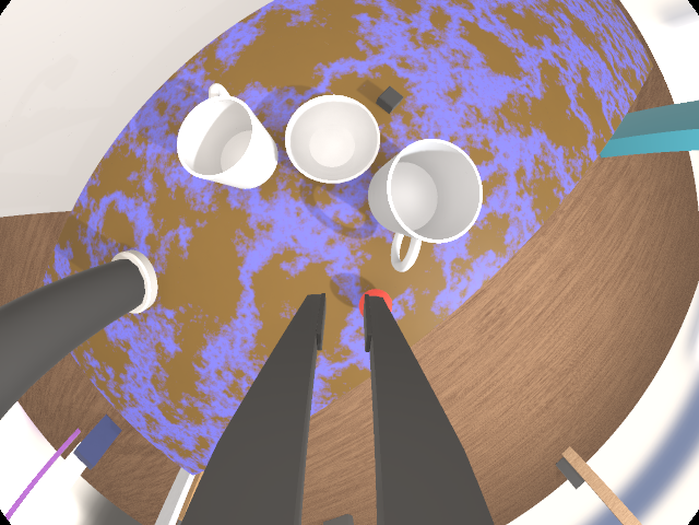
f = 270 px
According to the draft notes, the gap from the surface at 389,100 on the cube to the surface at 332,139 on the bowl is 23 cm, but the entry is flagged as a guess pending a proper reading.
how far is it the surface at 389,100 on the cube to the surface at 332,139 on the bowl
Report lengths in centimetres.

Around 8.2 cm, point to point.

